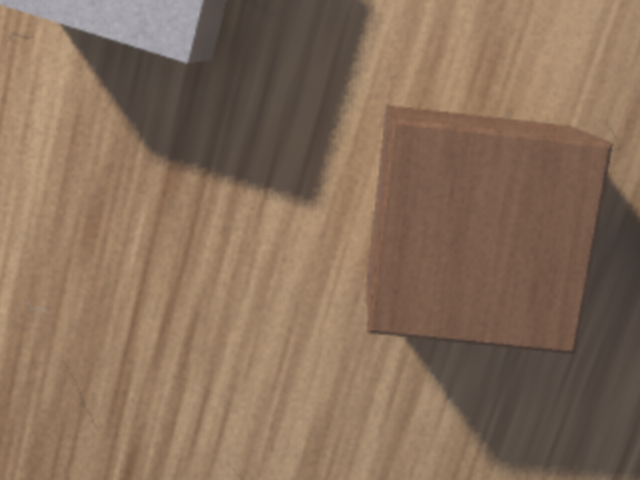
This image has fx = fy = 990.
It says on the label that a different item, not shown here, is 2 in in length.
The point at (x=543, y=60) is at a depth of 11 in.
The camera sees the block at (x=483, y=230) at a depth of 9 in.
